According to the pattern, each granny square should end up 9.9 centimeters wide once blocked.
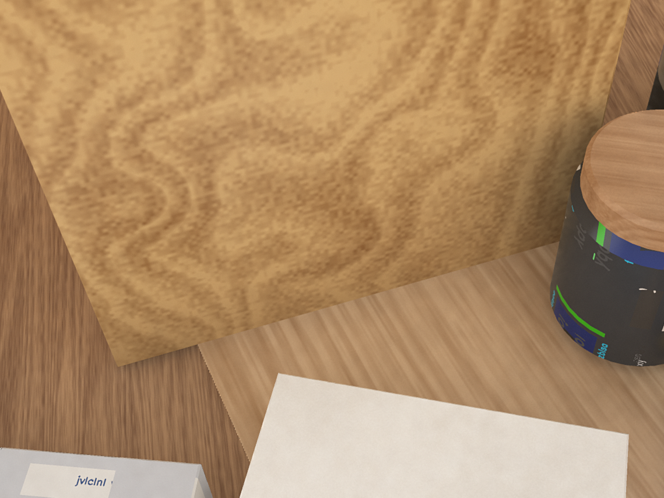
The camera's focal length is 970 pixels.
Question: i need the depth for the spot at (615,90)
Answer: Roughly 53.8 centimeters from the viewpoint.

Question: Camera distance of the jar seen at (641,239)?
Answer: Estimated at 36 centimeters.

